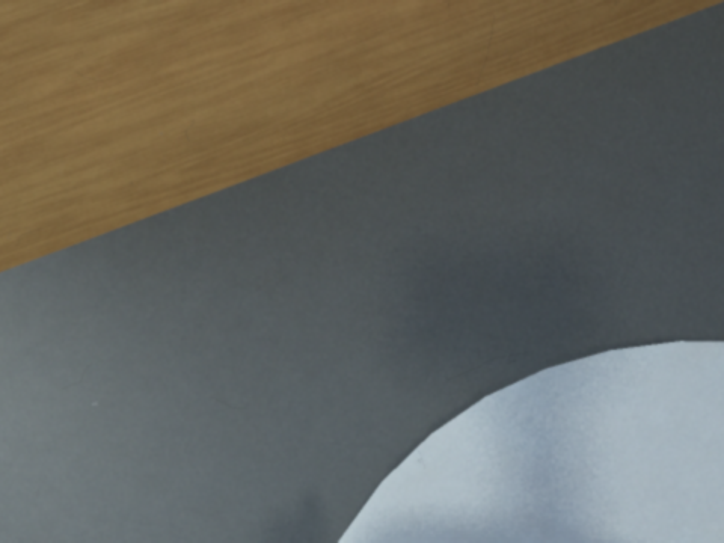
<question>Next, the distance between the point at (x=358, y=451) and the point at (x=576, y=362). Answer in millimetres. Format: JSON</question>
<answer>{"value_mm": 71}</answer>
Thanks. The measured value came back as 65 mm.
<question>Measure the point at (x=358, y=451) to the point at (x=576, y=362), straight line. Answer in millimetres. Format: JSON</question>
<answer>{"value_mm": 65}</answer>
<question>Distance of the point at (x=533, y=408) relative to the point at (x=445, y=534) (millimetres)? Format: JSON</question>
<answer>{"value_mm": 39}</answer>
